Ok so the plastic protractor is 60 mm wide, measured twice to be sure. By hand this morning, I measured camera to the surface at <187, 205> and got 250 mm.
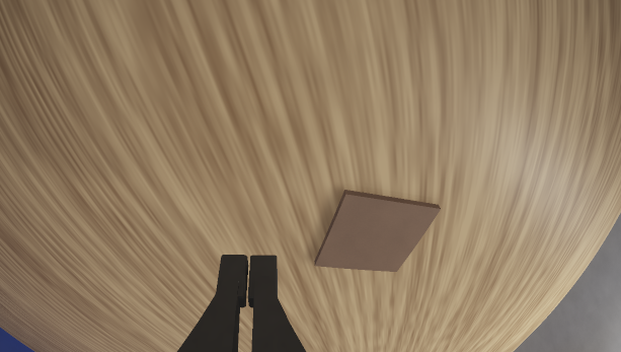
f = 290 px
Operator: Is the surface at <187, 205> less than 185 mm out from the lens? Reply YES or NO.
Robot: NO
